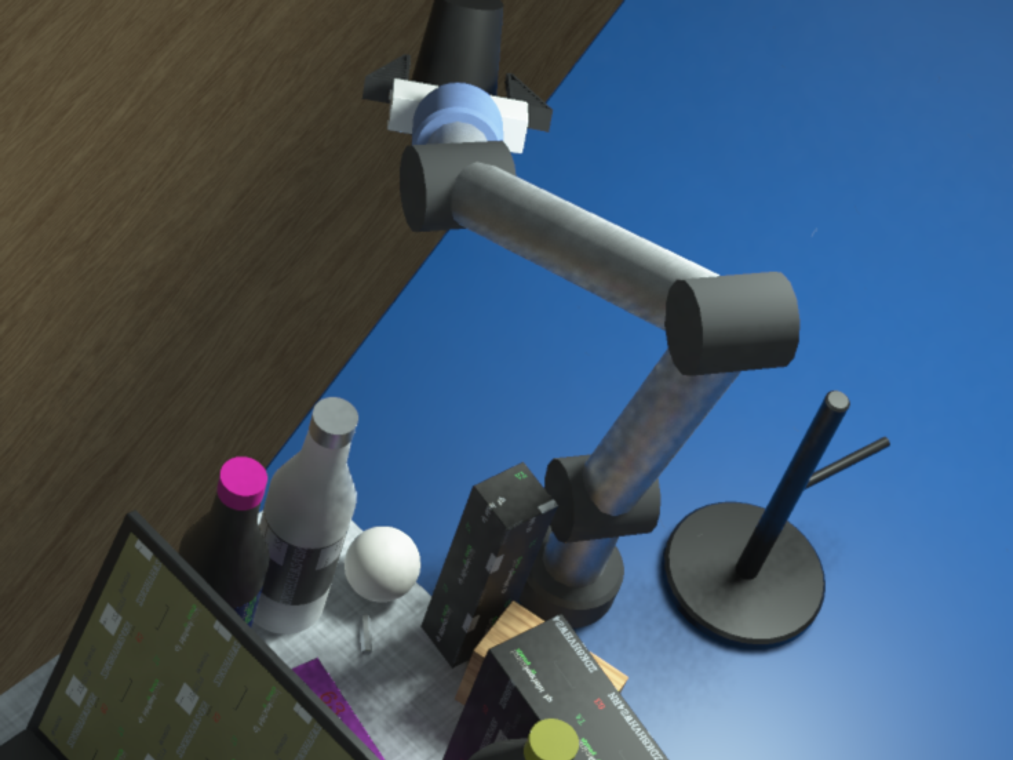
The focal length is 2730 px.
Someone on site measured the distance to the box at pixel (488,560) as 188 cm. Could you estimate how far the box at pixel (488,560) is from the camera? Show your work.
Depth = 188.0 cm (your figure)
Answer: 188.0 cm
